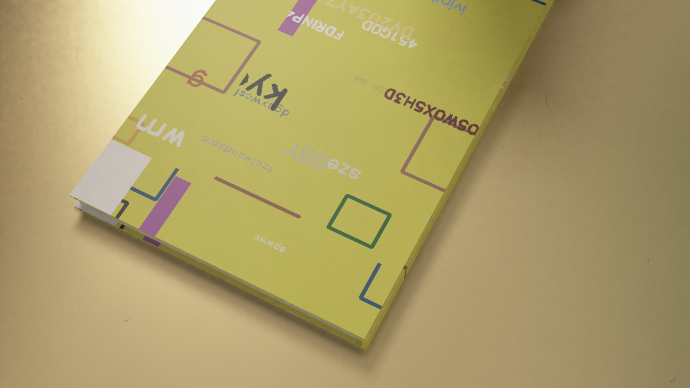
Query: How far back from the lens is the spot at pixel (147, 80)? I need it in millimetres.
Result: ~449 millimeters
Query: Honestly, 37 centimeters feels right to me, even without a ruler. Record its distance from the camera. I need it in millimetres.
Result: ~449 millimeters
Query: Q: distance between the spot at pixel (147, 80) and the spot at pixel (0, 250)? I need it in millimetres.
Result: ~97 millimeters
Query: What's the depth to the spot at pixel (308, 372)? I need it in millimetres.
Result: ~384 millimeters
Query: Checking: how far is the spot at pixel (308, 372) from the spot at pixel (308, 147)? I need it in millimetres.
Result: ~93 millimeters
